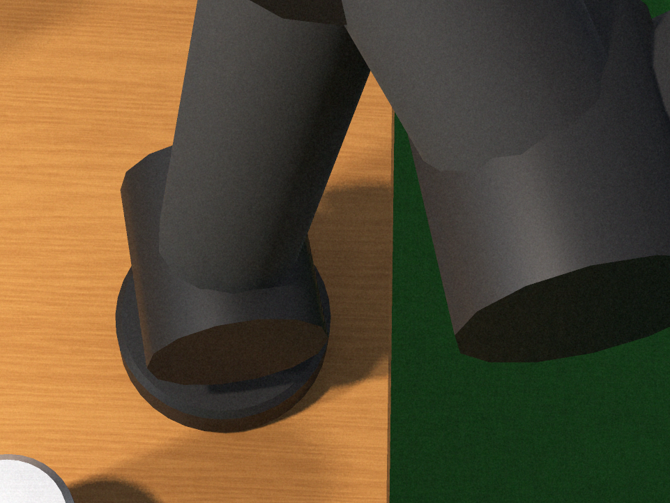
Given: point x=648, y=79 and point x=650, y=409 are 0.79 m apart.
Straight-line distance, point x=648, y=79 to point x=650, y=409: 0.79 m.
